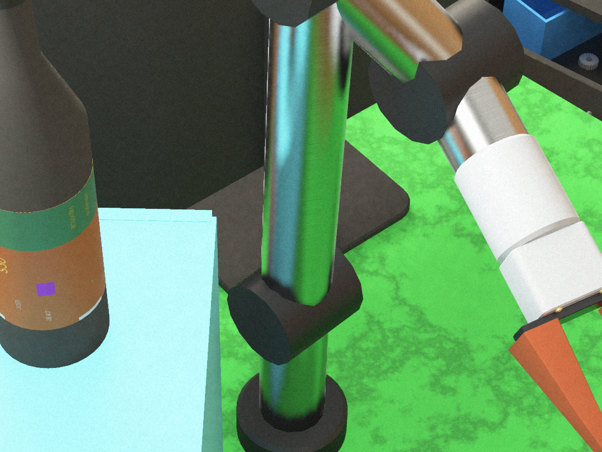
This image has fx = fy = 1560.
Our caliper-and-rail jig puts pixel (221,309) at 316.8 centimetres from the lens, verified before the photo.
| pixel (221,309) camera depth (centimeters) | 316.8 |
